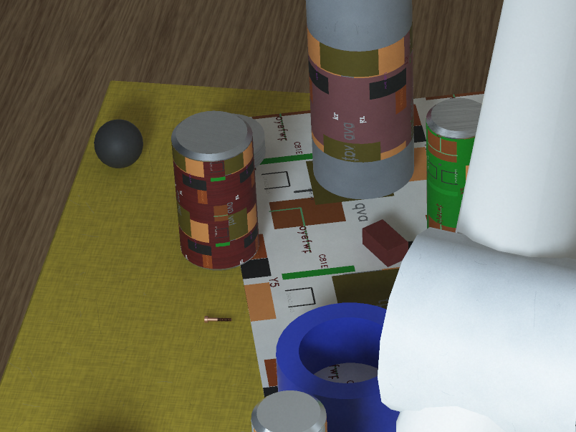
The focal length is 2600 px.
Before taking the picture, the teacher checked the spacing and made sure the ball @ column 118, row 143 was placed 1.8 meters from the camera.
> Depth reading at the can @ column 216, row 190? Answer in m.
1.68
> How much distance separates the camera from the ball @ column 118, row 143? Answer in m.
1.8
